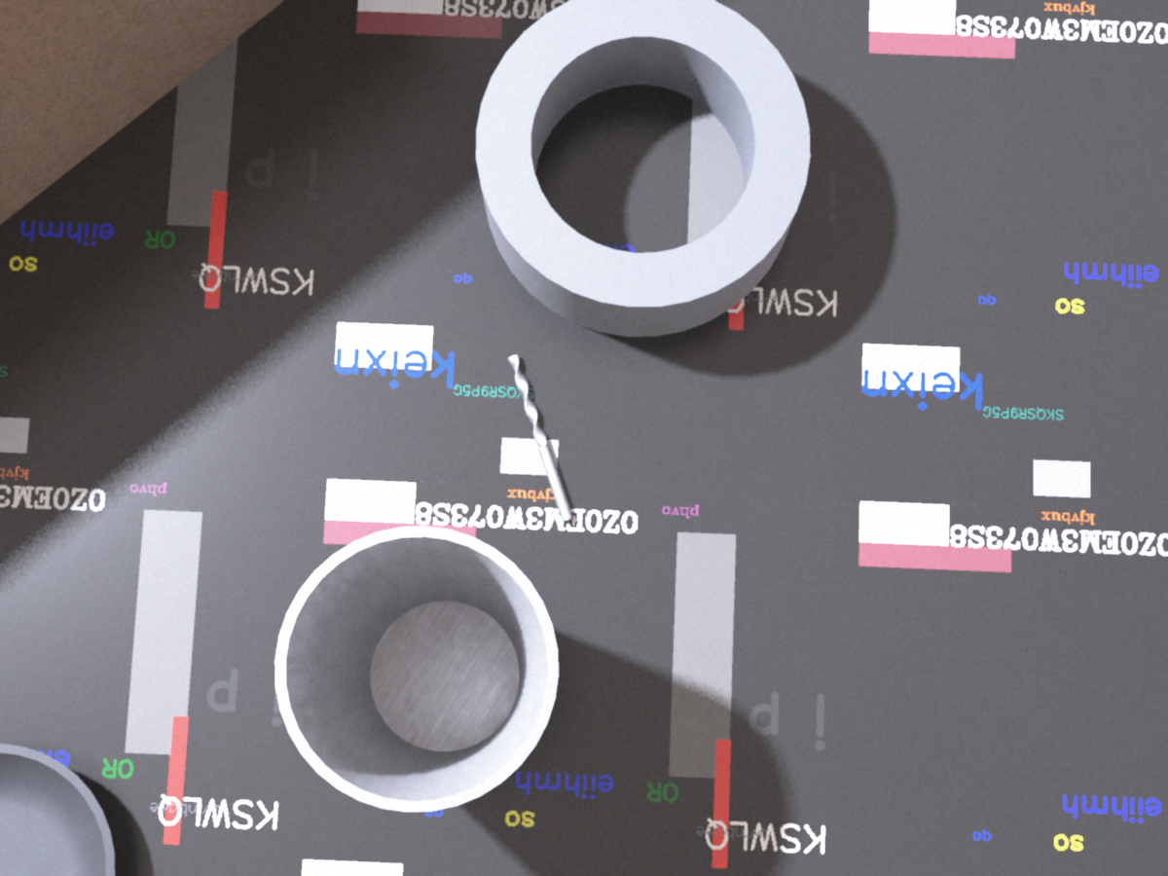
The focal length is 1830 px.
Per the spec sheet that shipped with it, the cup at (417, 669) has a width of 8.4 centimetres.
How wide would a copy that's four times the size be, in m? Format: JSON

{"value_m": 0.336}

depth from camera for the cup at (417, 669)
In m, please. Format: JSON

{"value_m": 0.649}

